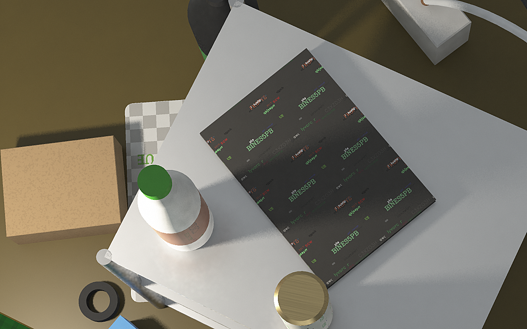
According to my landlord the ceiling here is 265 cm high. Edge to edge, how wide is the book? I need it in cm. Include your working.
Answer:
Depth ≈ 157.0 cm
Edges: (263, 211), (370, 123)
Span in pixels = √((370 - 263)² + (211 - 123)²) = 139 px
Focal length ≈ 1470 px
True span = depth × span in pixels / focal length = 157.0 × 139 / 1470 = 14.8 cm
